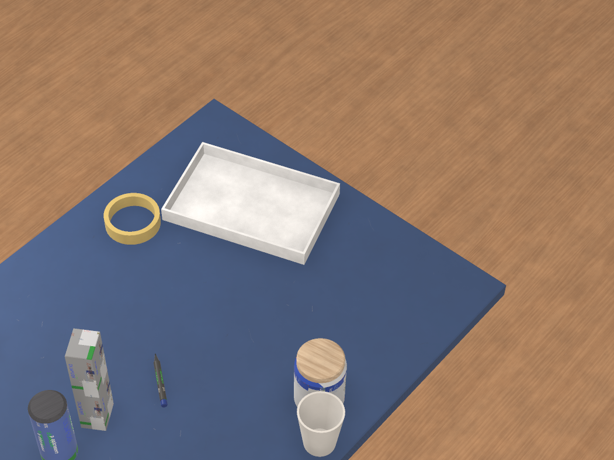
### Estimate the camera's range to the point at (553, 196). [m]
3.16 m

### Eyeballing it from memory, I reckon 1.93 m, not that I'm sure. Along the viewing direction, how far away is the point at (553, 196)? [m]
3.16 m

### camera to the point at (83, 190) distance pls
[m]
3.15 m

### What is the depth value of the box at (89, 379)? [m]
1.77 m

